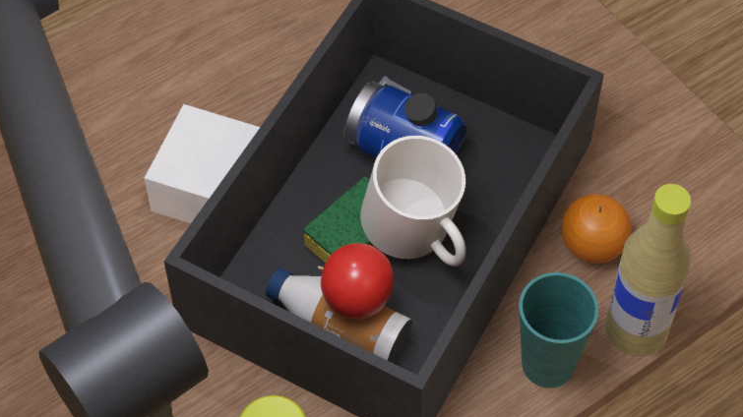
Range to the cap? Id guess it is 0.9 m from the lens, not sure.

1.57 m.

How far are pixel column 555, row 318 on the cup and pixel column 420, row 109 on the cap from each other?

0.24 m.

